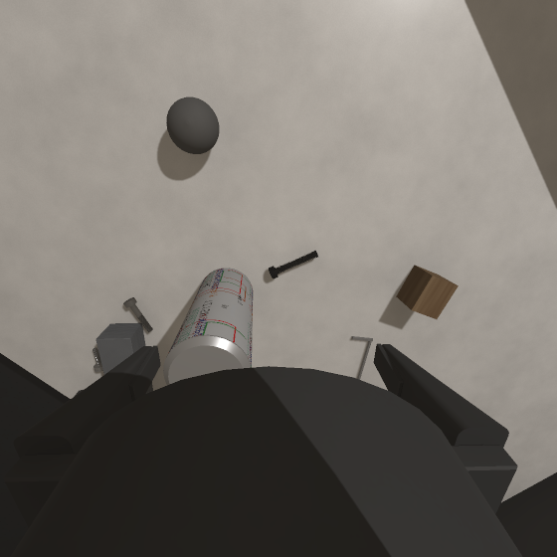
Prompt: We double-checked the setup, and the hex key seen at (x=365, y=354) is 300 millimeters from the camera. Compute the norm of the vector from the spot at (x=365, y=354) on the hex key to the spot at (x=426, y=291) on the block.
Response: ~92 millimeters.

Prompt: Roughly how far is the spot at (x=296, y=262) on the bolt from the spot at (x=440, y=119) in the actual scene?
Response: ~160 millimeters.

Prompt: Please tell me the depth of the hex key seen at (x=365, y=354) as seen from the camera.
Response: 300 millimeters.

